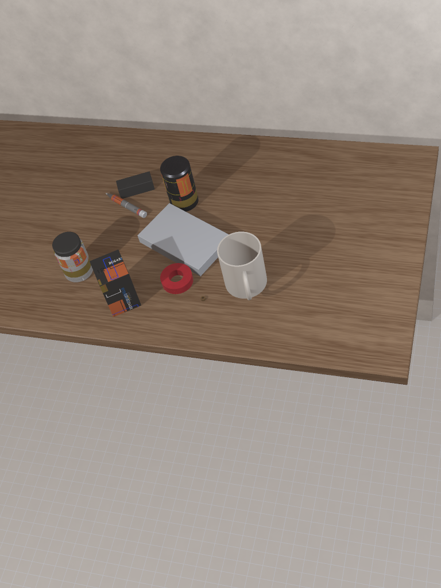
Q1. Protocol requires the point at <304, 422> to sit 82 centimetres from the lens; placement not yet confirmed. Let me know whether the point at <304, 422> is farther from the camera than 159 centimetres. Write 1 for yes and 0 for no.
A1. 1

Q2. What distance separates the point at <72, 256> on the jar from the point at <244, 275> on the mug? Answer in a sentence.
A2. The point at <72, 256> on the jar and the point at <244, 275> on the mug are 38 centimetres apart.

